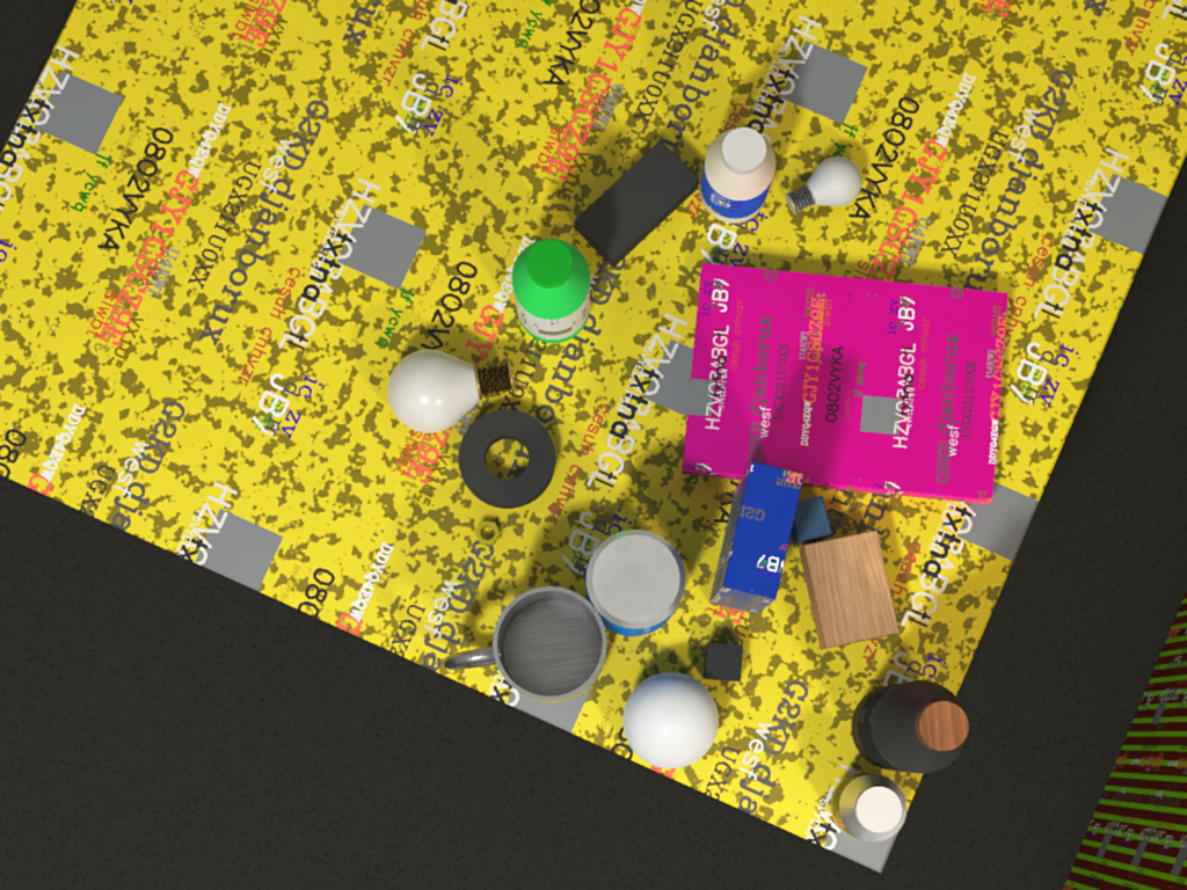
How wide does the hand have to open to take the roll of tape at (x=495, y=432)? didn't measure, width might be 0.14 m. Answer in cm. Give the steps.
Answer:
Depth: about 159.0 cm
Edges: (458, 458), (554, 458)
Size in pixels = 554 - 458 = 96 px
Focal length: about 2230 px
Physical size = depth * size in pixels / focal length = 159.0 * 96 / 2230 = 6.8 cm
